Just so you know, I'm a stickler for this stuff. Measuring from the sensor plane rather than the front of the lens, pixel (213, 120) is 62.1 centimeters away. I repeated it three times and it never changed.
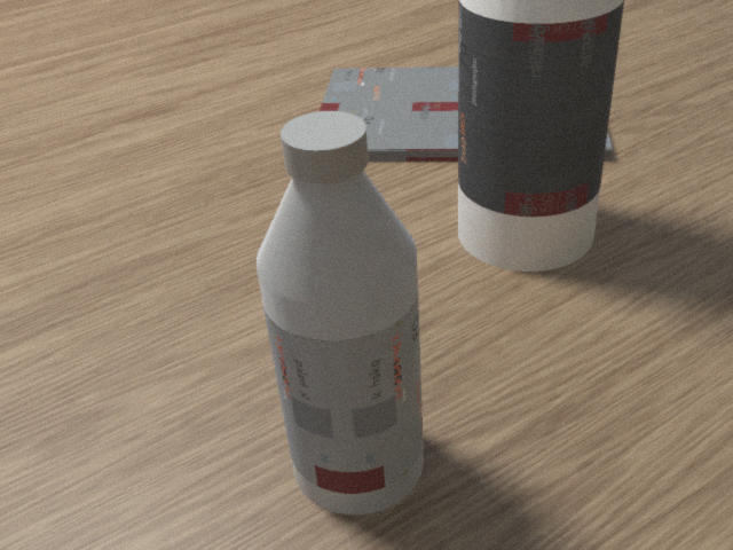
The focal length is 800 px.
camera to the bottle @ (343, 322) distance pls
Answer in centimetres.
26.2

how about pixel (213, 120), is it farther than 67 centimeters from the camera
Nope.

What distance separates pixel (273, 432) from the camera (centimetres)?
36.1

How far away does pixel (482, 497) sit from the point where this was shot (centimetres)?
32.5

